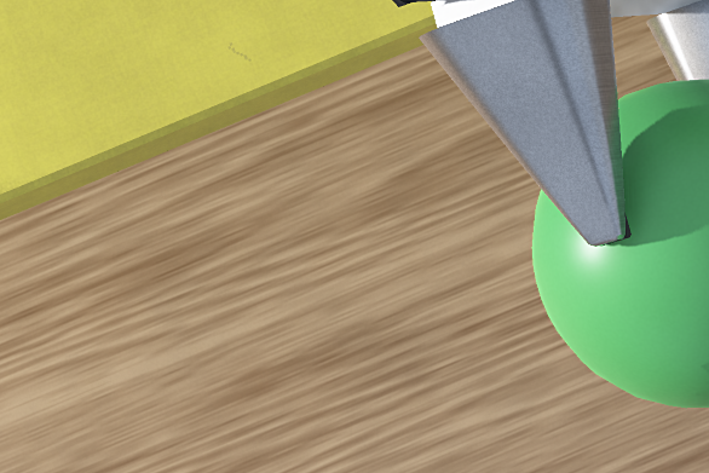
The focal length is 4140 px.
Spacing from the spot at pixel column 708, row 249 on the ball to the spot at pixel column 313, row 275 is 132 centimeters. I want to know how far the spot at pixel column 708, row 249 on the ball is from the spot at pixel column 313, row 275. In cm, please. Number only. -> 132
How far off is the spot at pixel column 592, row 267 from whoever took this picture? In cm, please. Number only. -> 111
